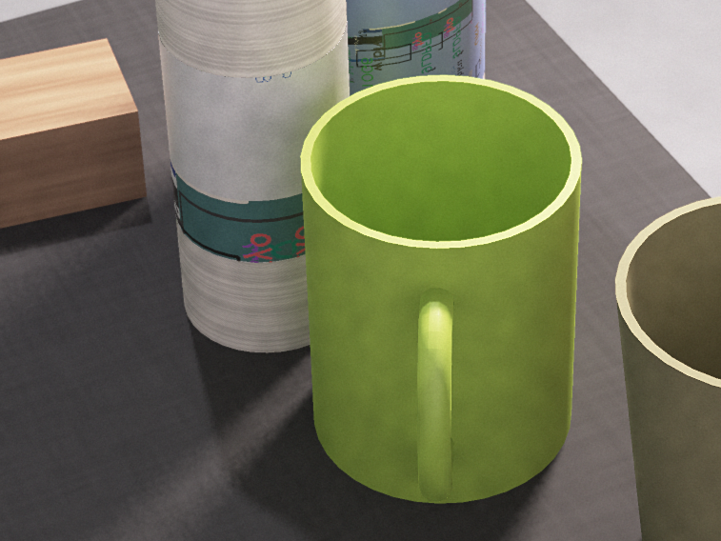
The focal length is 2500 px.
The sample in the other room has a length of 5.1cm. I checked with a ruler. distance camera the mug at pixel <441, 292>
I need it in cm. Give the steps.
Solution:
True span ≈ 13.7 cm
Edges: (441, 75), (441, 502)
Span in pixels = 502 − 75 = 427 px
Depth = focal length × true span / span in pixels = 2500 × 13.7 / 427 = 80.2 cm
